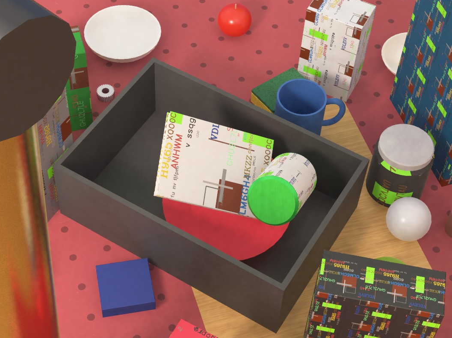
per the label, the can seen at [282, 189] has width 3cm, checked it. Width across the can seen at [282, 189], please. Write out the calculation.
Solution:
Actual size = 3.0 cm (from the question)
So the width is 3.0 cm.
